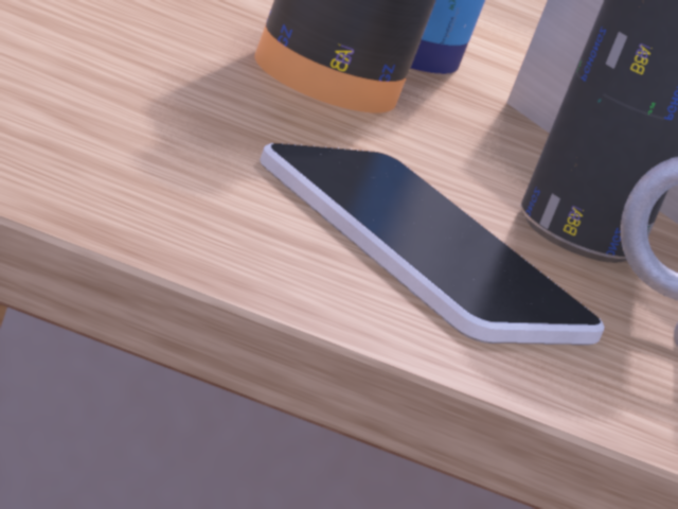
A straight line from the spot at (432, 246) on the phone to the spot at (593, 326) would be 6.7 centimeters long.
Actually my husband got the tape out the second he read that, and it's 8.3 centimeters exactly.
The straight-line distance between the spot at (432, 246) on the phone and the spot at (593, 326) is 8.3 centimeters.
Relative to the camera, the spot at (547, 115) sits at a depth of 141.9 centimeters.
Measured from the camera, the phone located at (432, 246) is 114.4 centimeters away.
